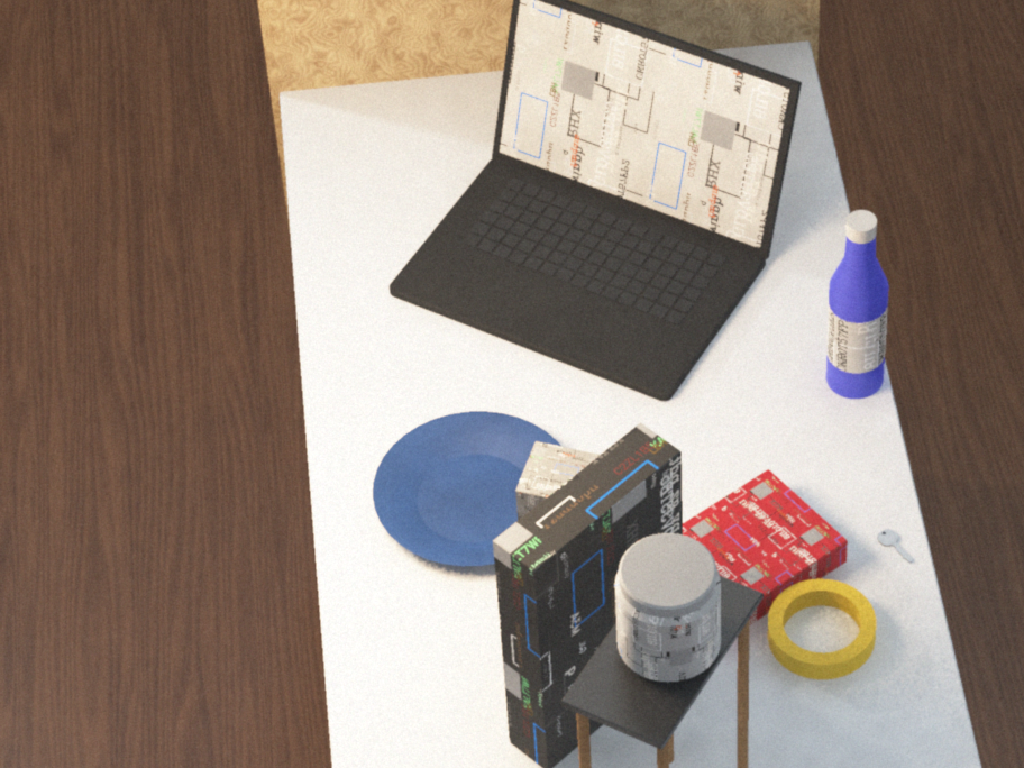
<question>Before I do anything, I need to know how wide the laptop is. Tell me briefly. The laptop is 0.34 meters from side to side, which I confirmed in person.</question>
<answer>You said it's 0.34 meters.</answer>
